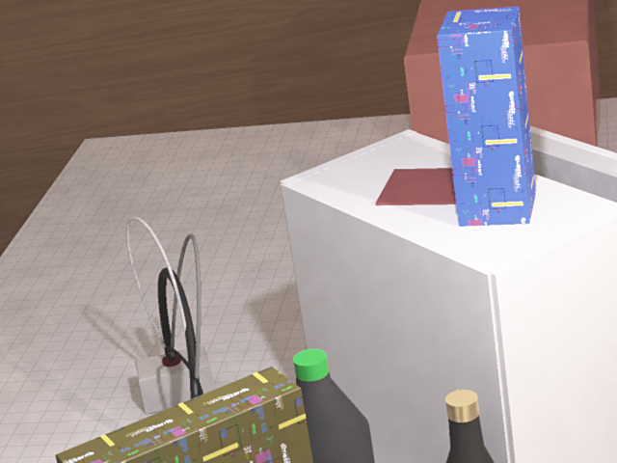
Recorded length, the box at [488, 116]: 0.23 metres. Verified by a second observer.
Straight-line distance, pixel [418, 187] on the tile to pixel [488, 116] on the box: 0.19 metres.
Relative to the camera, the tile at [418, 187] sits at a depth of 1.87 metres.
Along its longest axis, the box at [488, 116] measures 0.23 metres.
